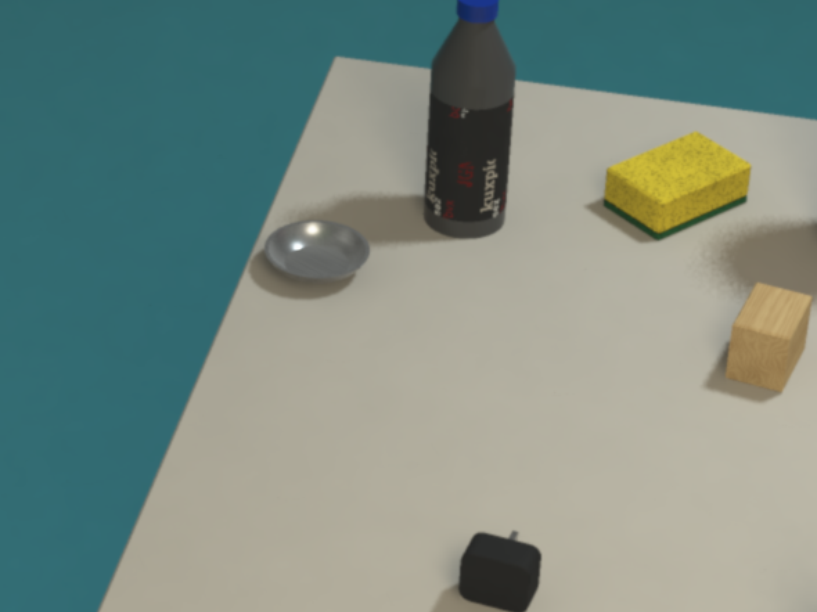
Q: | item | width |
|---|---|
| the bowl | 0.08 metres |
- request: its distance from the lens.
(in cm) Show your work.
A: True span: about 8.0 cm (your figure)
Endpoints: (265, 252), (369, 252)
Span in the image = 369 - 265 = 104 px
Focal length: about 2850 px
Depth = focal length * true span / span in the image = 2850 * 8.0 / 104 = 219.2 cm
